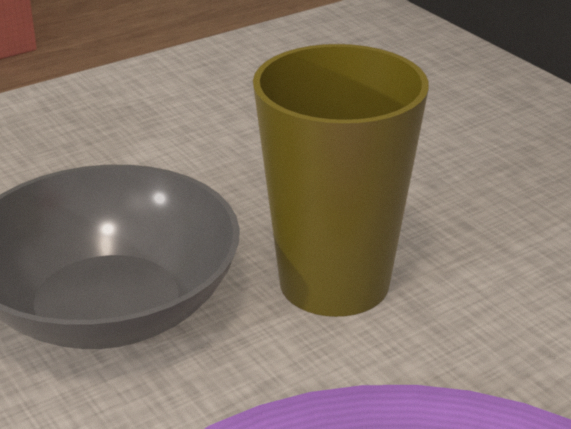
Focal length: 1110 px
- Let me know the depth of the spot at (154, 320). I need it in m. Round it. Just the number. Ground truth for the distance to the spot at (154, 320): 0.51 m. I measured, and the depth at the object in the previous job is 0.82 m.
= 0.51
